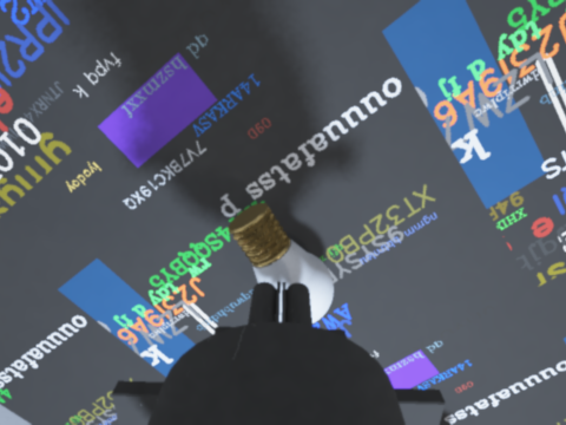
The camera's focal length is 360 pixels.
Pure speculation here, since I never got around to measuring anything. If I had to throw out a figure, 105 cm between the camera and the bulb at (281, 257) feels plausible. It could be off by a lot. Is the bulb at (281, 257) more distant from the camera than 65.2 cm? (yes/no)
No
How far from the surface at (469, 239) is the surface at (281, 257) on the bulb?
About 12.3 cm
